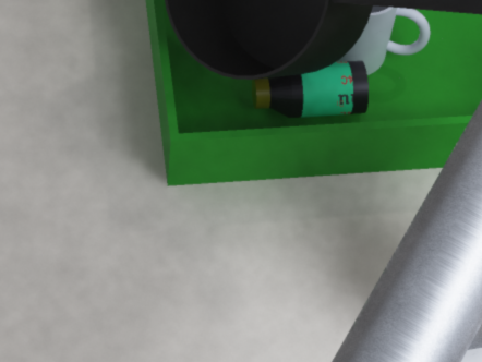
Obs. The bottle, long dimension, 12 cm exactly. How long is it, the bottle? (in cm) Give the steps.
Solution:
Actual size ≈ 12.0 cm (your figure)
So the length is 12.0 cm.
